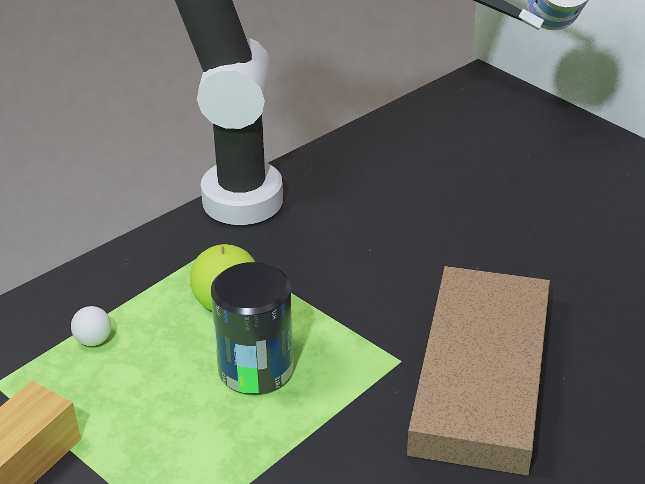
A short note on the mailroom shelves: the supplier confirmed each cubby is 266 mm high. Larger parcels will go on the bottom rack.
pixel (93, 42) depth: 2979 mm
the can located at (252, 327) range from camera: 1014 mm
